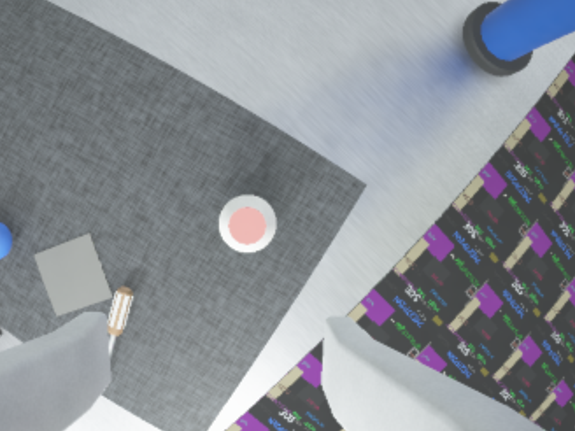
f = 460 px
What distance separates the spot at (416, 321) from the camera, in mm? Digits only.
1199

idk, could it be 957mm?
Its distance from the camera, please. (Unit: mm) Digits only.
1199

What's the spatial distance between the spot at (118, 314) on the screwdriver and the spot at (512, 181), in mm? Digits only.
1129

